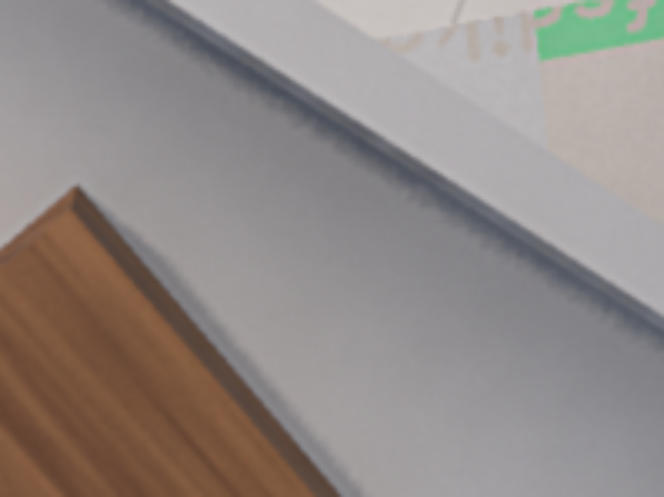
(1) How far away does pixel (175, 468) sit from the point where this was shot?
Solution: About 164 mm.
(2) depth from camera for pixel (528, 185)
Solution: About 148 mm.
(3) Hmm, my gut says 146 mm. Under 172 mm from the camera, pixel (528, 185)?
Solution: Yes.
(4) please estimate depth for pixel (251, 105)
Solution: About 186 mm.
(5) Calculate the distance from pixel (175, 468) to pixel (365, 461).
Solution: About 41 mm.
